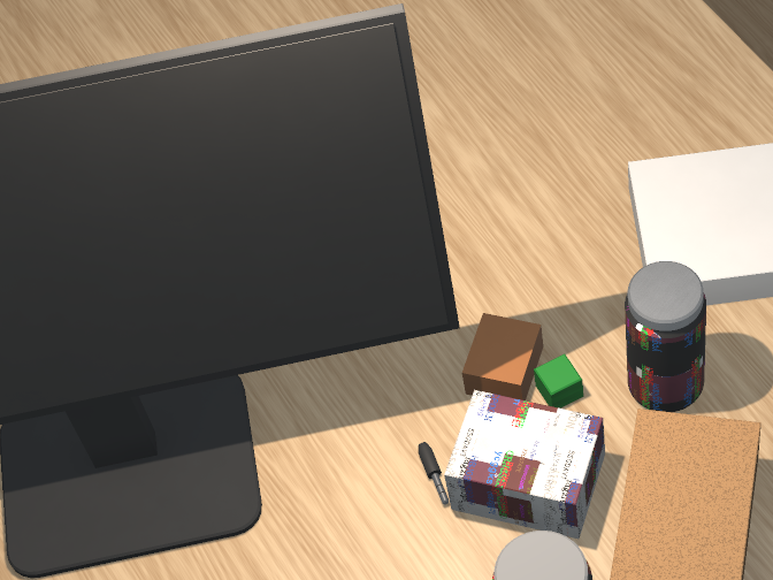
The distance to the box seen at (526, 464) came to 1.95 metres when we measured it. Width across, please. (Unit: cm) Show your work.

Depth = 195.0 cm (given)
Opposite edges: (454, 446), (596, 479)
Apparent span = sqrt((596 - 454)**2 + (479 - 446)**2) = 146 px
Focal length ~ 1880 px
Actual span = depth * apparent span / focal length = 195.0 * 146 / 1880 = 15.1 cm
